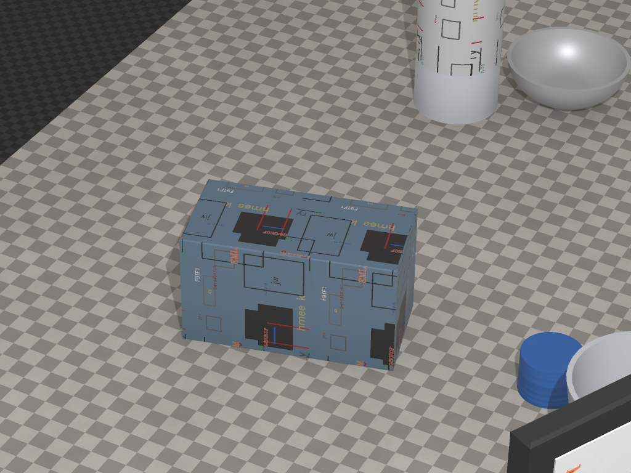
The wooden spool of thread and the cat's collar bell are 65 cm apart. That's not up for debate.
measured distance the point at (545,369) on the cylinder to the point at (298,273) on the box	15 cm
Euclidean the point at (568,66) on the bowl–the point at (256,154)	25 cm
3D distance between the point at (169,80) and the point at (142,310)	27 cm
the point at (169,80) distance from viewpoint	147 cm
